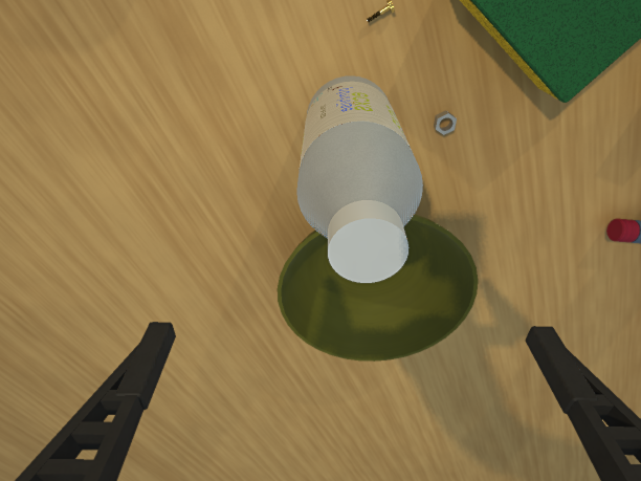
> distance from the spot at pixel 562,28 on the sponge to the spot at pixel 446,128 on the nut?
8.2 cm
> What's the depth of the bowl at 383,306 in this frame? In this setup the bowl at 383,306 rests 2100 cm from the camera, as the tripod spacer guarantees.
2100 cm can't be right. It looks like about 35.2 cm.
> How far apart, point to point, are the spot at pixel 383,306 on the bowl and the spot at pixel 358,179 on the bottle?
21.8 cm
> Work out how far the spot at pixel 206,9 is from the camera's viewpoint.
23 cm
